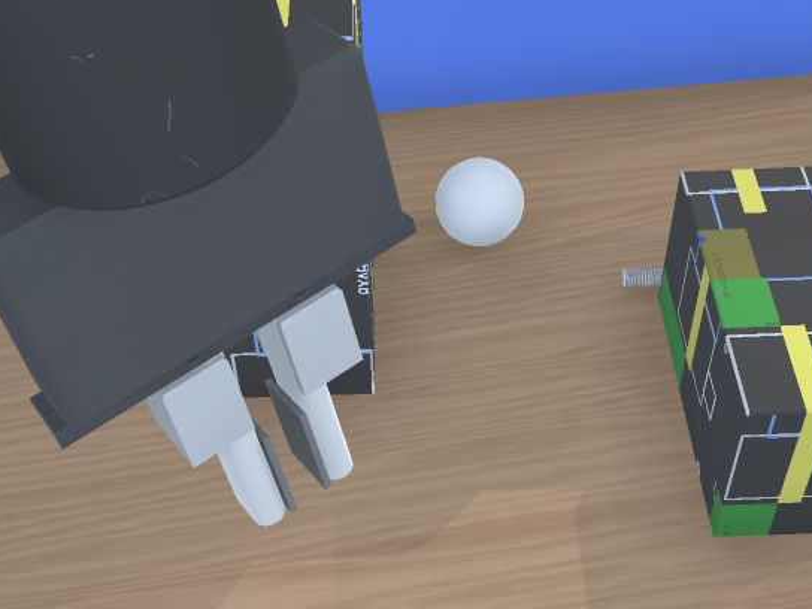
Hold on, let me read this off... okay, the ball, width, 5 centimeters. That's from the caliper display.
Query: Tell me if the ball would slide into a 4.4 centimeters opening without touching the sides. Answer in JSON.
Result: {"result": false}
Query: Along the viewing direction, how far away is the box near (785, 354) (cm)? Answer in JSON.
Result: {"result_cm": 58.5}
